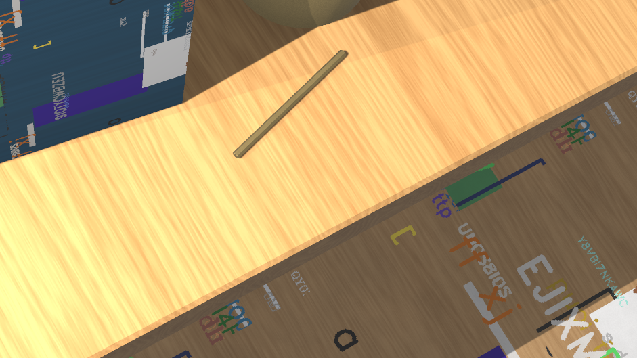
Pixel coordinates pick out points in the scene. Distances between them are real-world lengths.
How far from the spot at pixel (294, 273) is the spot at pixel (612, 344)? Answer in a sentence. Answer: The distance is about 28.3 cm.
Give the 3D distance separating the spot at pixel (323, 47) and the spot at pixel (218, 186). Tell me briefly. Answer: Roughly 8 cm.
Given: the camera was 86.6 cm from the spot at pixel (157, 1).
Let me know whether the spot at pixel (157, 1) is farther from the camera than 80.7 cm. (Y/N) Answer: Y
